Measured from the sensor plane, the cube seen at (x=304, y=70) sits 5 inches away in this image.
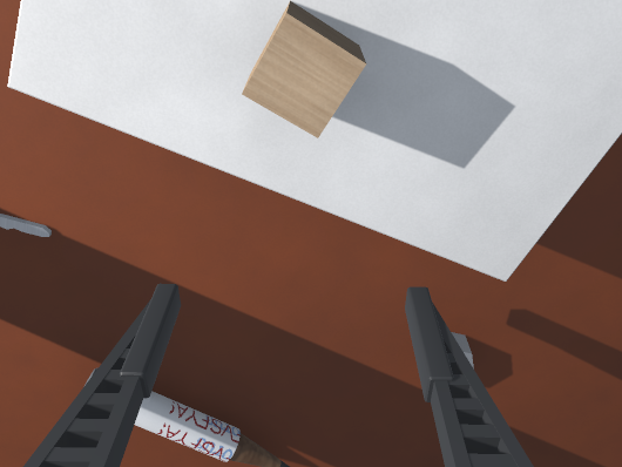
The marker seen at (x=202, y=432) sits 11.3 inches from the camera.
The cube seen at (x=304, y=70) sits 5 inches from the camera.
